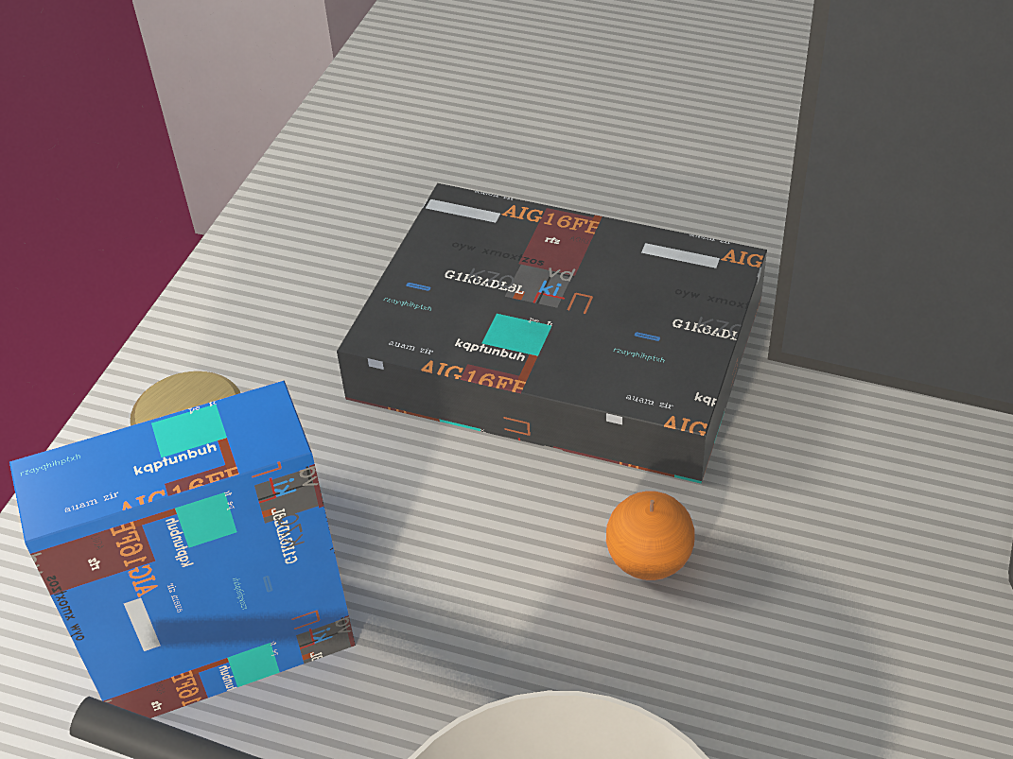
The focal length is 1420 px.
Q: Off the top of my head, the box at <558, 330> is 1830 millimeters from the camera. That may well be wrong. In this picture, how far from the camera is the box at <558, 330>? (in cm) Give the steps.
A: Actual size ≈ 28.8 cm
Edge pixels: (377, 282), (738, 367)
Apparent size = √((738 − 377)² + (367 − 282)²) = 371 px
Distance from the camera = focal length × actual size ÷ apparent size = 1420 × 28.8 ÷ 371 = 110.2 cm
